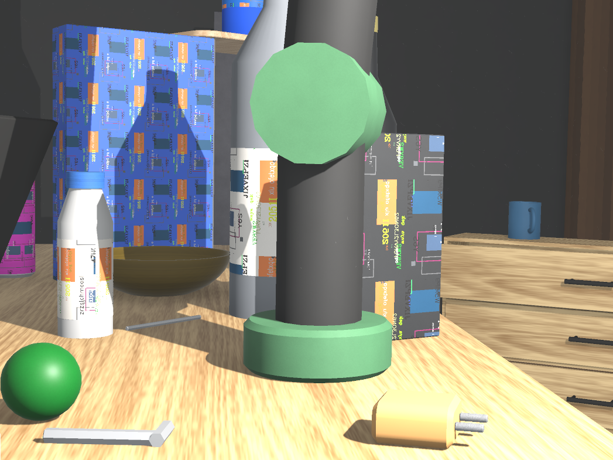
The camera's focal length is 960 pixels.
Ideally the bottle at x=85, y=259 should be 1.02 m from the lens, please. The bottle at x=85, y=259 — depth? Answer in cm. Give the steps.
True size ≈ 4.3 cm
Endpoints: (57, 254), (113, 254)
Apparent size = 113 - 57 = 56 px
Depth = focal length · true size / apparent size = 960 · 4.3 / 56 = 73.7 cm
